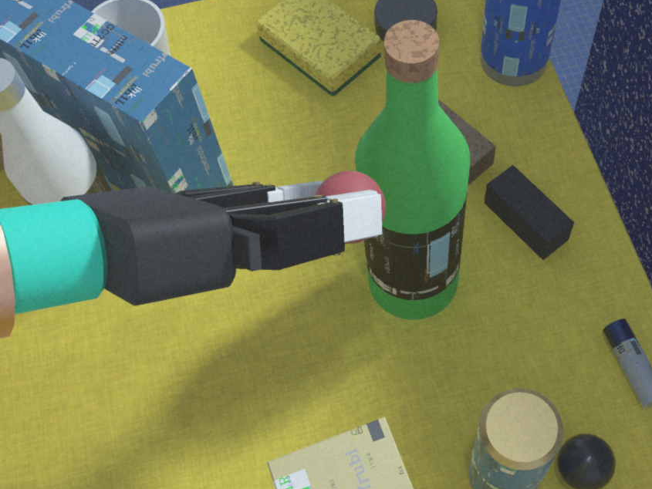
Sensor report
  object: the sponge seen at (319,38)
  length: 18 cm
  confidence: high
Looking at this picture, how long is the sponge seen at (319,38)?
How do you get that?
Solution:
Physical size = 18.0 cm (as stated)
No estimate is needed, so the answer is 18.0 cm.
